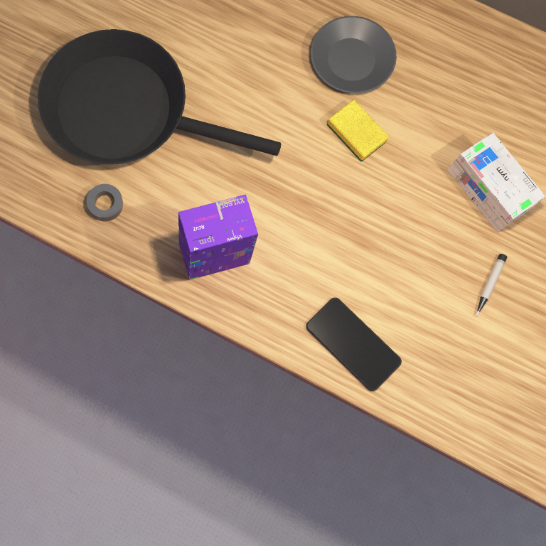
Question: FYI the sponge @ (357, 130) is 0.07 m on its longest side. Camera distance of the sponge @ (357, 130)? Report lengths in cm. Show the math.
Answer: Real size = 7.0 cm (as stated)
Opposite edges: (339, 110), (375, 150)
Size in pixels = √((375 - 339)² + (150 - 110)²) = 54 px
Focal length ≈ 840 px
Distance = focal length × real size / size in pixels = 840 × 7.0 / 54 = 108.9 cm
